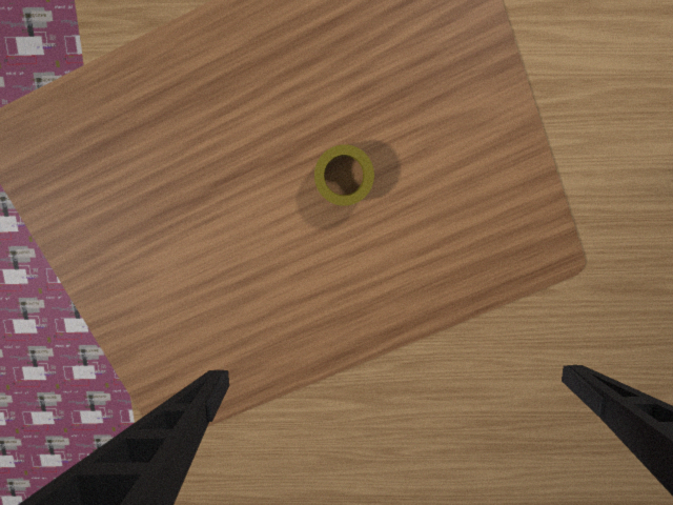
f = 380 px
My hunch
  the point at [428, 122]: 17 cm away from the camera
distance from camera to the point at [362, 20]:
29.4 cm.
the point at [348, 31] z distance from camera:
29.6 cm.
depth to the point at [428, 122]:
31 cm.
